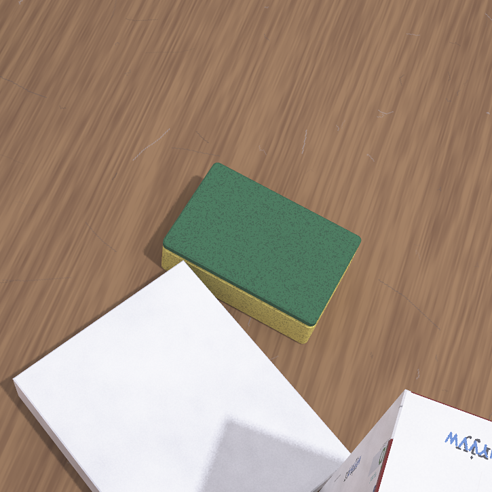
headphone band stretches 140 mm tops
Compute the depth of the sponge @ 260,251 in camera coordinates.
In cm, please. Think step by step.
Physical span ≈ 7.3 cm
Edge pixels: (228, 303), (286, 198)
Span in the image = √((286 − 228)² + (303 − 198)²) = 120 px
Focal length ≈ 960 px
Depth = focal length × physical span / span in the image = 960 × 7.3 / 120 = 58.4 cm
